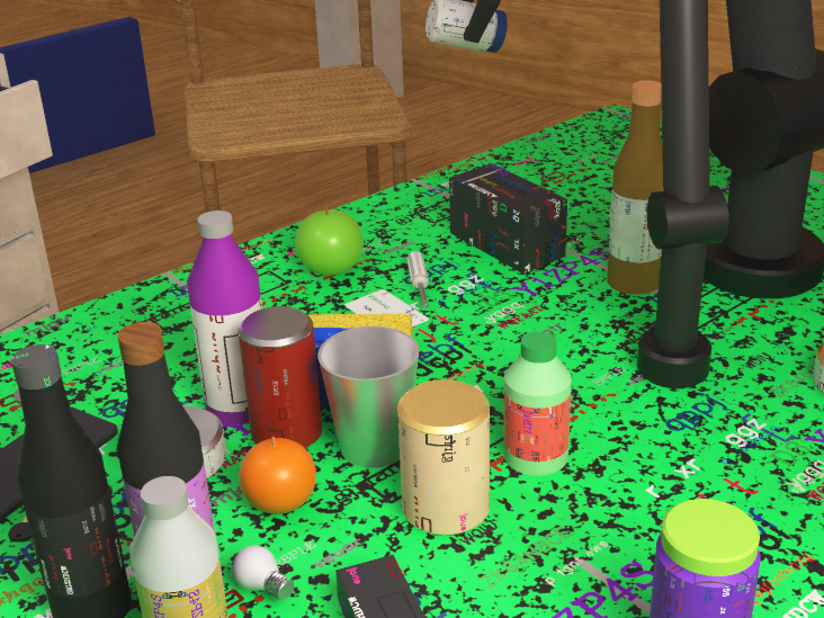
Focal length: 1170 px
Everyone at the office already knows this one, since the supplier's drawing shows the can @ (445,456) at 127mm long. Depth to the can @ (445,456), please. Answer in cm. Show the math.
Actual size = 12.7 cm, as given
Opposite edges: (443, 379), (443, 535)
Size in pixels = 535 - 379 = 156 px
Distance from the camera = focal length * actual size / size in pixels = 1170 * 12.7 / 156 = 95.2 cm
